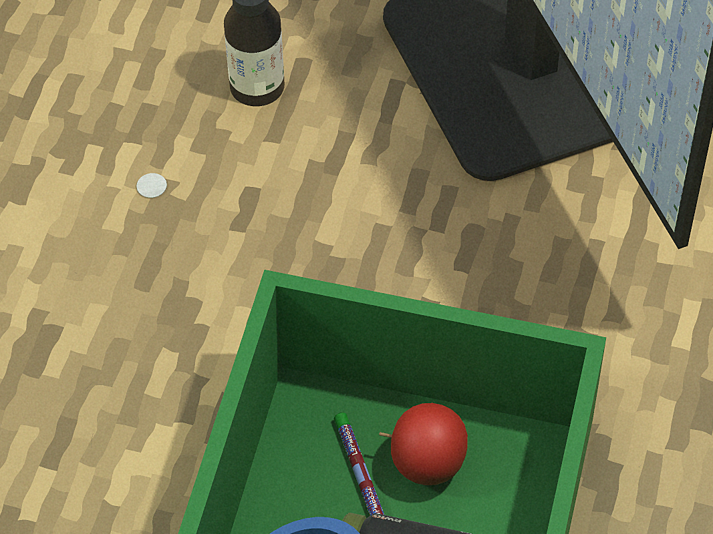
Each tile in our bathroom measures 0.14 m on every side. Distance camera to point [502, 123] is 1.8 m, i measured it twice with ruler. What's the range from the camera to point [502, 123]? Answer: Depth: 1.8 m.
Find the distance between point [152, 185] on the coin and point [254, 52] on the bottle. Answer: Straight line: 0.14 m.
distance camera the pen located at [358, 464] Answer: 1.61 m from the camera.
